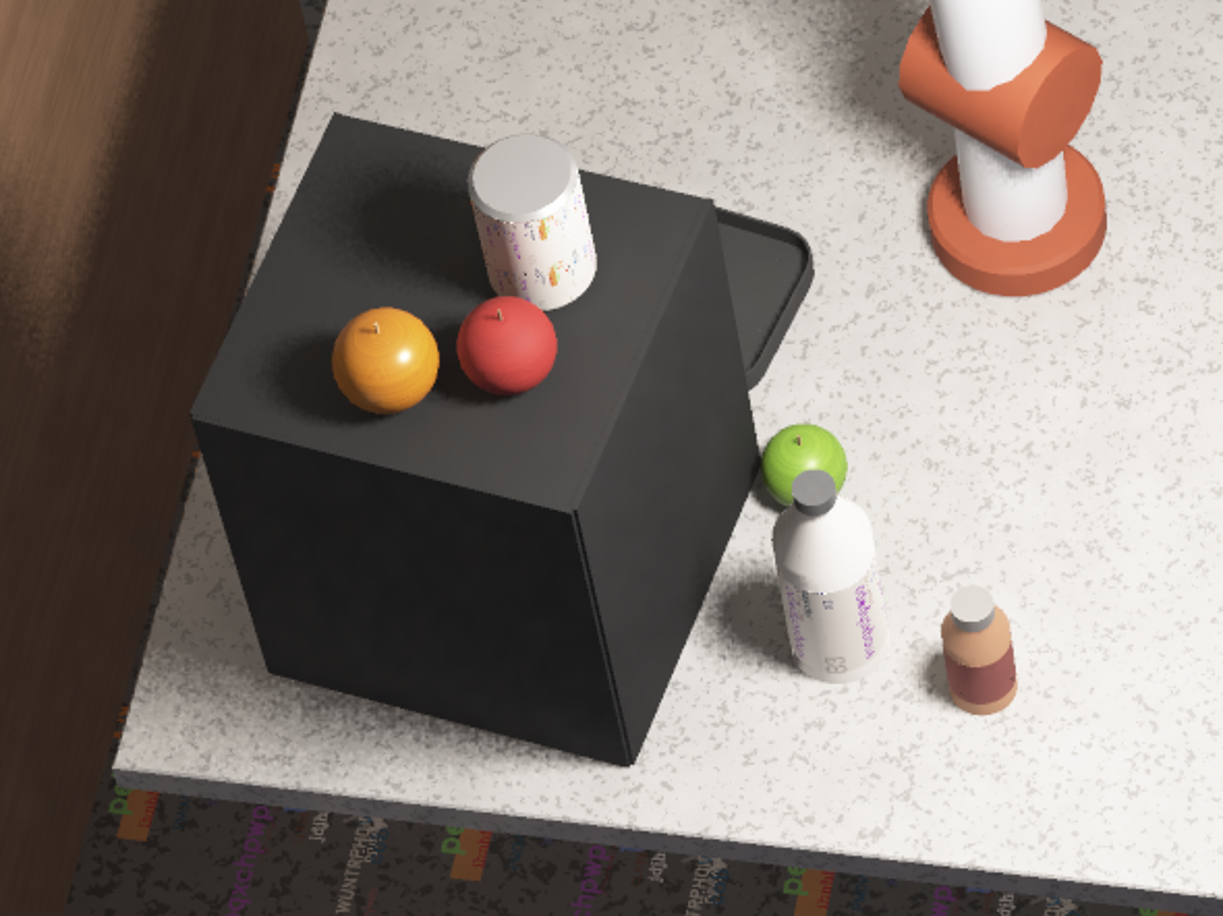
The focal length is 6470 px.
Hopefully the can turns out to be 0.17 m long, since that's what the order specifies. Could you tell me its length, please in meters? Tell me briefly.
The longest visible dimension of the can is 0.12 m.
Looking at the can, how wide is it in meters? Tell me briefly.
For the can, the width is 0.07 m.
